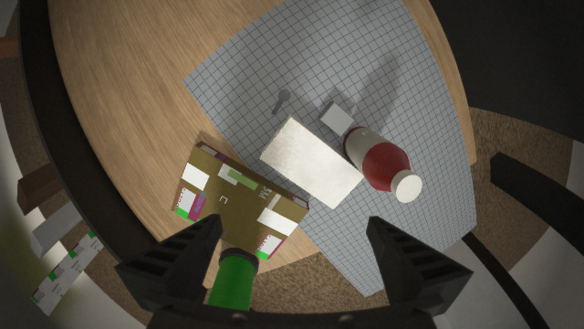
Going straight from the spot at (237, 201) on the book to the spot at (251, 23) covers 28.8 centimetres.
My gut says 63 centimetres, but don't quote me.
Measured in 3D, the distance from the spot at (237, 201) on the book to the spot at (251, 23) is 28.8 centimetres.
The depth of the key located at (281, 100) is 30.7 centimetres.
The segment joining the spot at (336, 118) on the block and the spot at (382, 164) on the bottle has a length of 11.1 centimetres.
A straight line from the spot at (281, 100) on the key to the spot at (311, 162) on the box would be 10.4 centimetres long.
